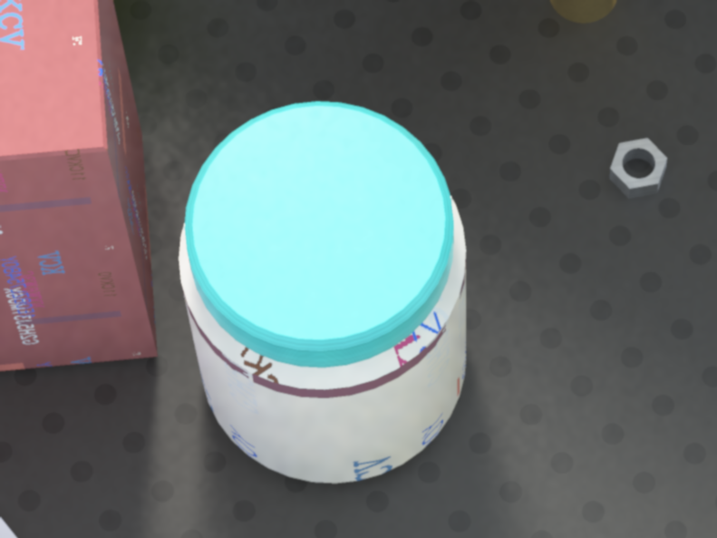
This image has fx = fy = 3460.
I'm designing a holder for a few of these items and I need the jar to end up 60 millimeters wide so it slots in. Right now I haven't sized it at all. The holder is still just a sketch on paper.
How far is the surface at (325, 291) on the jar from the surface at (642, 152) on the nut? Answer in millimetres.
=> around 139 millimeters
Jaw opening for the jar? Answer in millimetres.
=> around 65 millimeters
